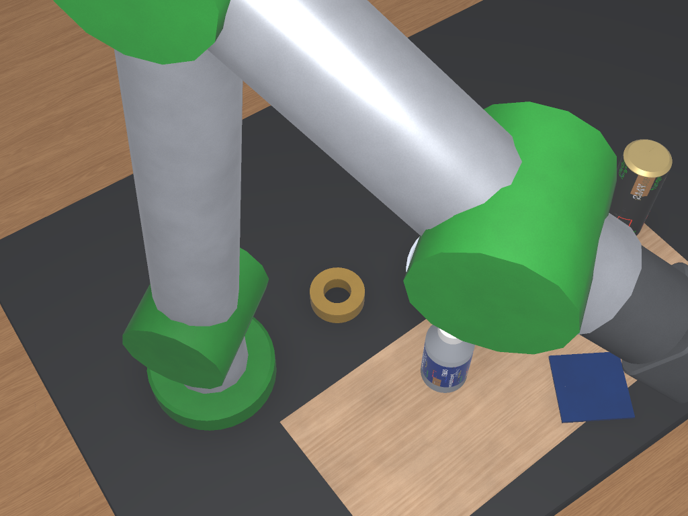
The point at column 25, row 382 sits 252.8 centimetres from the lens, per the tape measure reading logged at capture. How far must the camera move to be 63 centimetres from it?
189.8 centimetres
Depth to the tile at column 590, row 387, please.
128.5 centimetres
